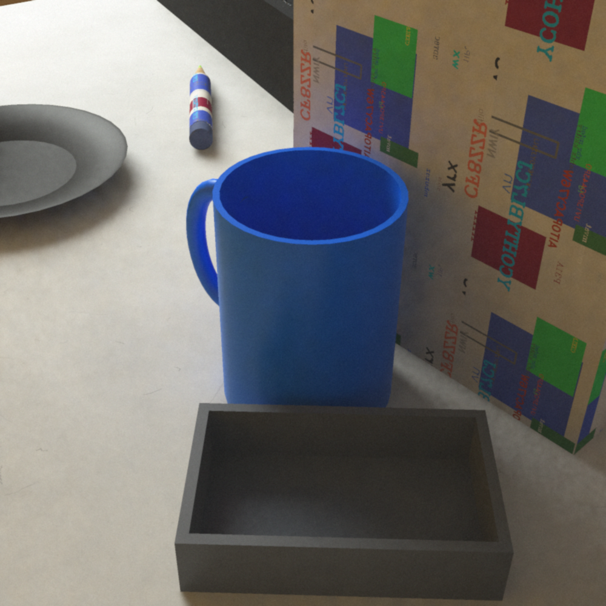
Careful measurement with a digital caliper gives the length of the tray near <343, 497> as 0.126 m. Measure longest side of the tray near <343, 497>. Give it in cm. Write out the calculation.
True size = 12.6 cm, as given
So the length is 12.6 cm.
